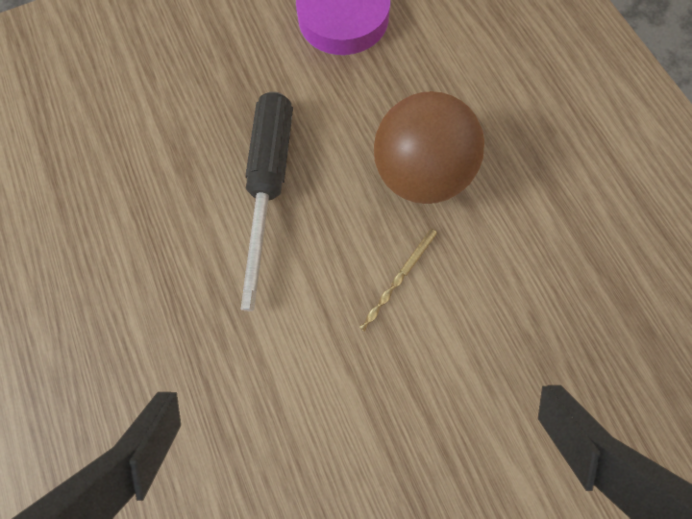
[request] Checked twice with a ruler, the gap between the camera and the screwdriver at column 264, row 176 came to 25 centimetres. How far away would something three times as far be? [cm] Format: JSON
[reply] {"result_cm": 75}
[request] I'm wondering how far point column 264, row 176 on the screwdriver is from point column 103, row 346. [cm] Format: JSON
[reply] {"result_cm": 12.5}
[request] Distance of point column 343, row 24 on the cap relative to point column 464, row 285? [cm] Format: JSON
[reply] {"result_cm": 17.7}
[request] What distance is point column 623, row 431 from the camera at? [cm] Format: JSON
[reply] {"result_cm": 22.8}
